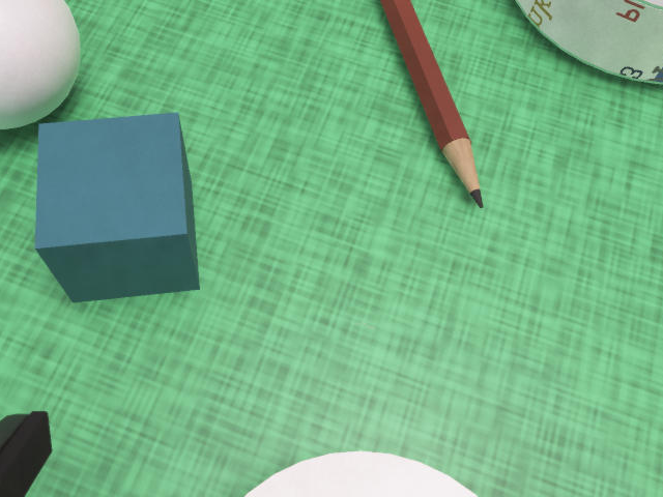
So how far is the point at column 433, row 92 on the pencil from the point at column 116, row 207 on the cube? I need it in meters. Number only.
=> 0.095
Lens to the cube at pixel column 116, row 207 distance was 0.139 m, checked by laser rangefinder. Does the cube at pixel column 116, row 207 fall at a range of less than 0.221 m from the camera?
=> yes
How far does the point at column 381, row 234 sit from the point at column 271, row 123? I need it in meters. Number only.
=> 0.043
